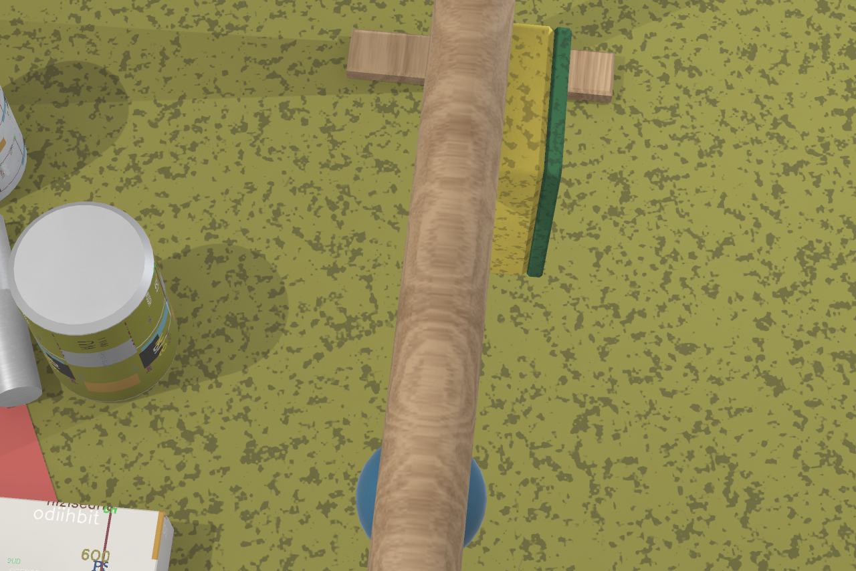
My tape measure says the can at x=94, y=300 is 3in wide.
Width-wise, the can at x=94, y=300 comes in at 3in.
